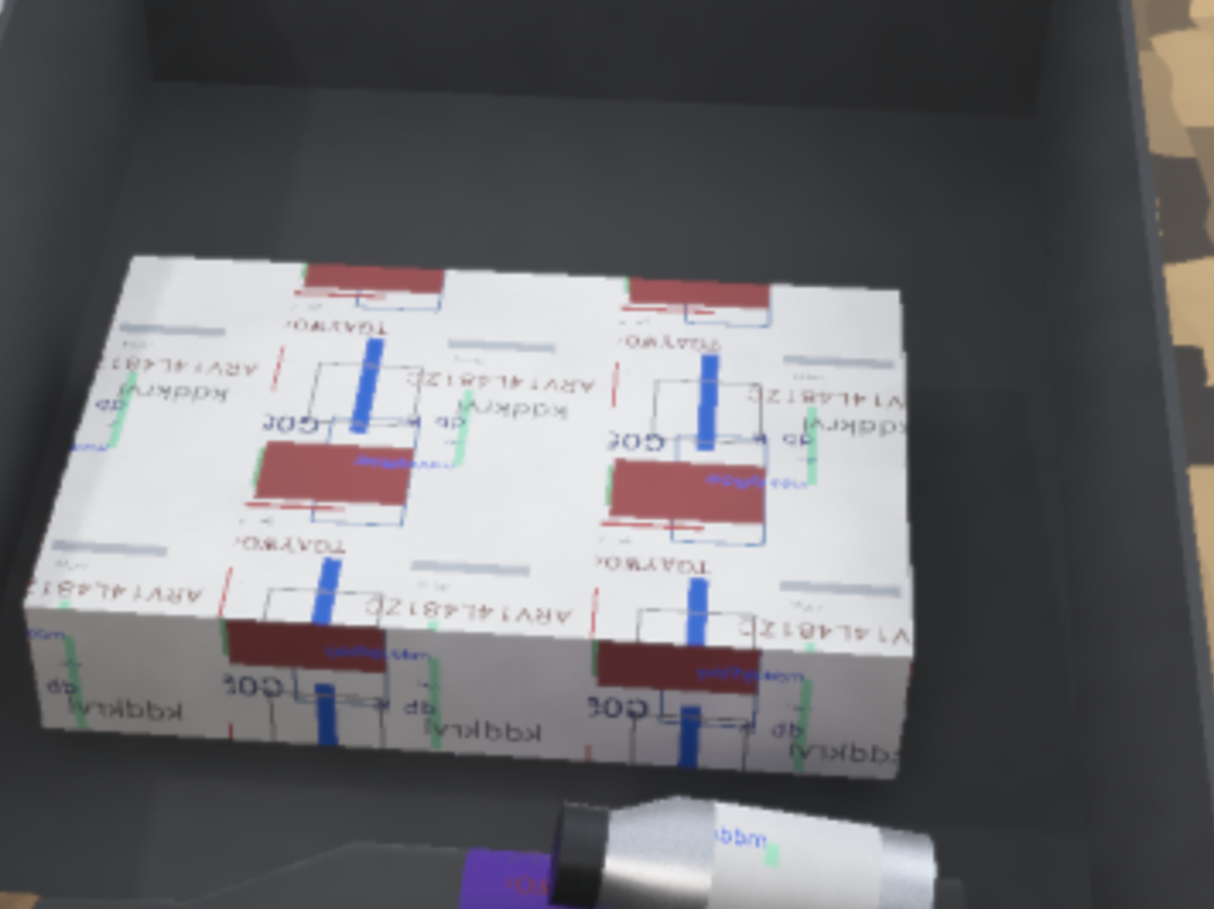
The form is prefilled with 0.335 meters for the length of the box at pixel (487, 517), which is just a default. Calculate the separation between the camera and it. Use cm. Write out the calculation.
True span ≈ 29.2 cm
Edges: (63, 484), (906, 536)
Apparent span = √((906 − 63)² + (536 − 484)²) = 845 px
Focal length ≈ 2710 px
Depth = focal length × true span / apparent span = 2710 × 29.2 / 845 = 93.6 cm
